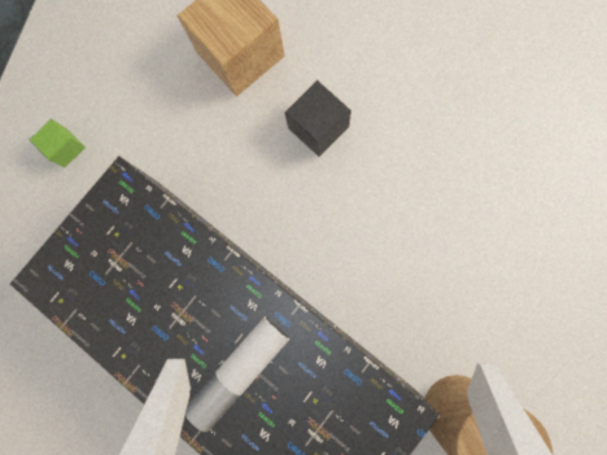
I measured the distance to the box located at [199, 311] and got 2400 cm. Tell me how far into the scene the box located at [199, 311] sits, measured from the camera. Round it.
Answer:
That 2400 cm doesn't fit this picture. I'd estimate 26 cm.
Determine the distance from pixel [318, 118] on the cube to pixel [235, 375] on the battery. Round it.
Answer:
17 cm
